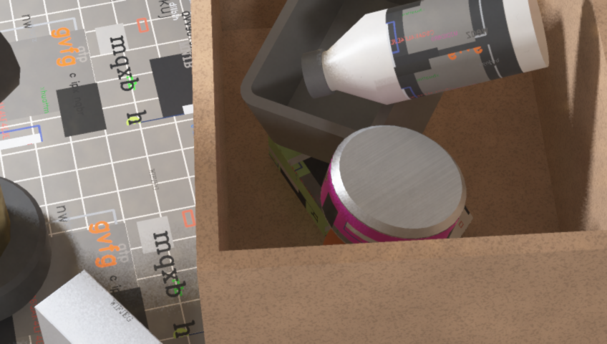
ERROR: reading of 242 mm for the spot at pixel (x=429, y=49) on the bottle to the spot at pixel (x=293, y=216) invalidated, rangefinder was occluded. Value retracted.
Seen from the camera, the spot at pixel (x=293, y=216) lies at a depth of 1204 mm.
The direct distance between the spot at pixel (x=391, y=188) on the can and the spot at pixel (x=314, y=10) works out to 208 mm.
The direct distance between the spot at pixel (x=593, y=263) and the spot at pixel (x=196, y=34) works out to 277 mm.
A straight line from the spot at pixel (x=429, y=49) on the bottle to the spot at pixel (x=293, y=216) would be 222 mm long.
